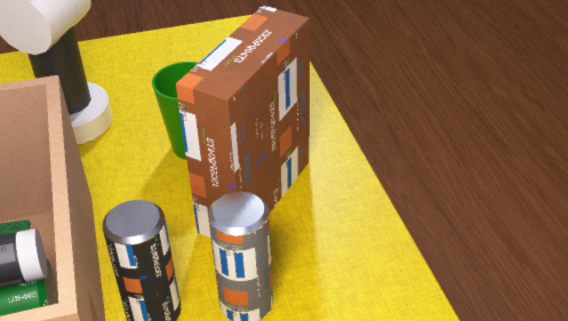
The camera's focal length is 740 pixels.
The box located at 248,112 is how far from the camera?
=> 70.6cm
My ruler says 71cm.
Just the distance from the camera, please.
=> 71cm
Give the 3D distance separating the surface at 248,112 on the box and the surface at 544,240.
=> 134.9cm
